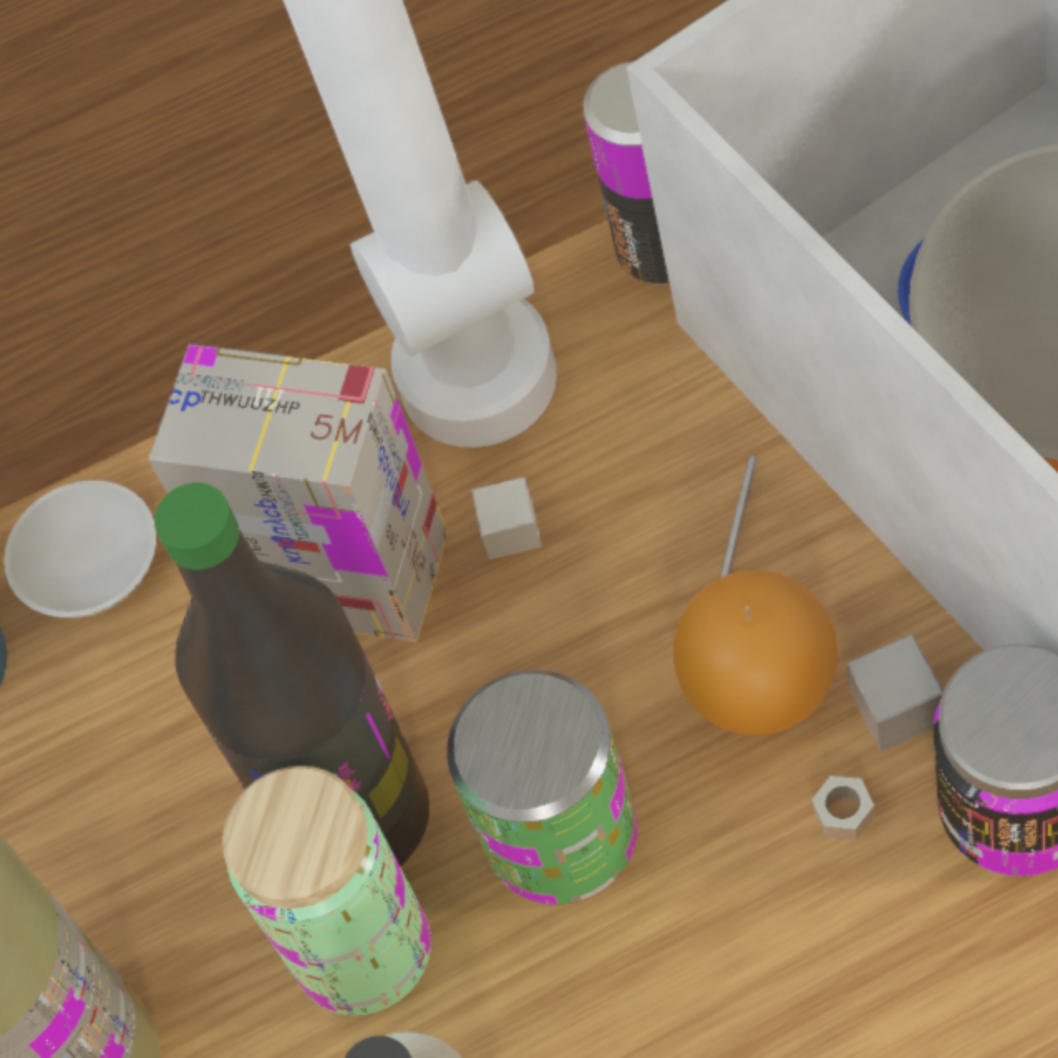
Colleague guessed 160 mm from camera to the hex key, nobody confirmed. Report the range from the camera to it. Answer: roughly 1374 mm
